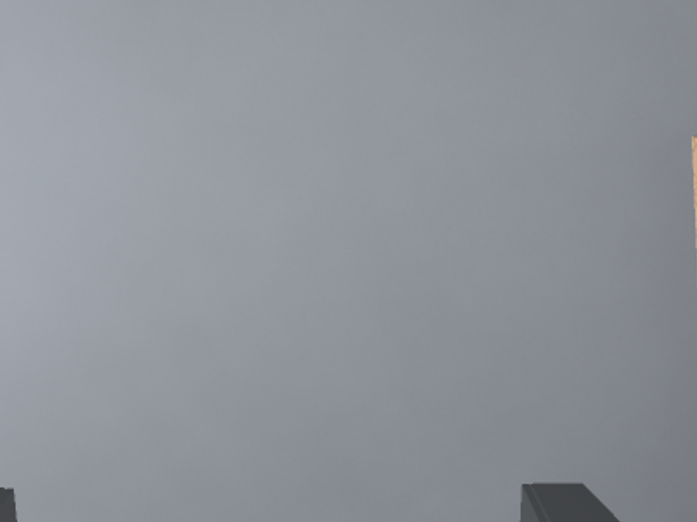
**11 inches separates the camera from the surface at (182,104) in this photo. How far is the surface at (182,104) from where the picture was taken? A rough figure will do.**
11 inches

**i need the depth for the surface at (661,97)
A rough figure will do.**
11 inches

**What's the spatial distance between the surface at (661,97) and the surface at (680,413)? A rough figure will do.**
5 inches

